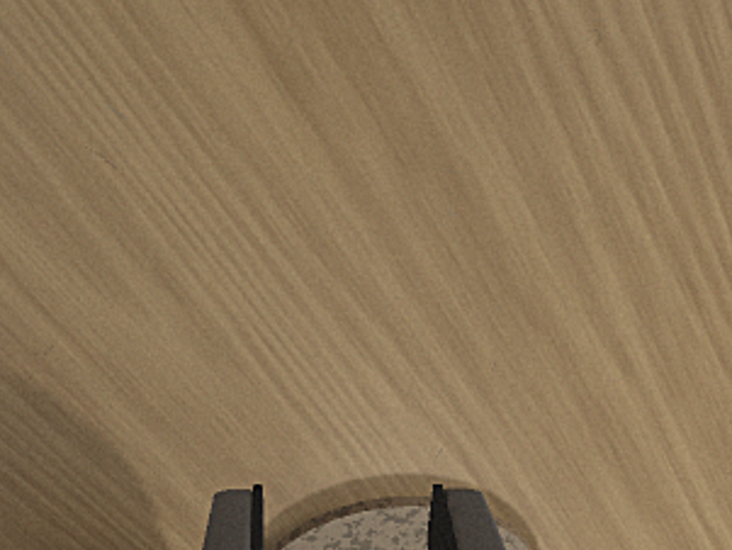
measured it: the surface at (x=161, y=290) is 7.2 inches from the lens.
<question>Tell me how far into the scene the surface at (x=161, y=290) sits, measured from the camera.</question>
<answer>7.2 inches</answer>
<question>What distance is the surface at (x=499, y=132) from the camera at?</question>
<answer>around 6.8 inches</answer>
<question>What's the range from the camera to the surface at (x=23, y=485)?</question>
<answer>around 8.2 inches</answer>
